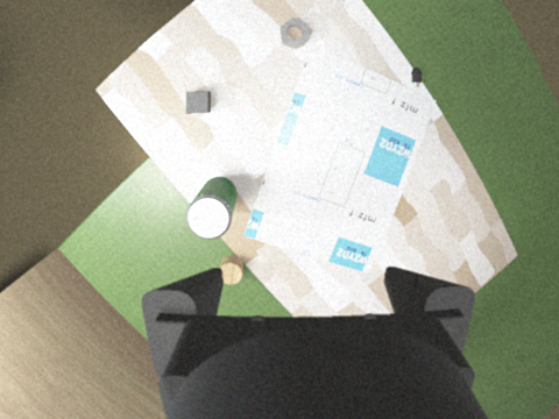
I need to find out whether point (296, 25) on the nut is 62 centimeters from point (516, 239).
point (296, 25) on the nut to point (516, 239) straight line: 54 centimeters
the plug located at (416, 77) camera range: 52 centimeters
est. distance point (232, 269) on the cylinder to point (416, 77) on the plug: 40 centimeters
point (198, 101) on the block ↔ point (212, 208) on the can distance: 16 centimeters
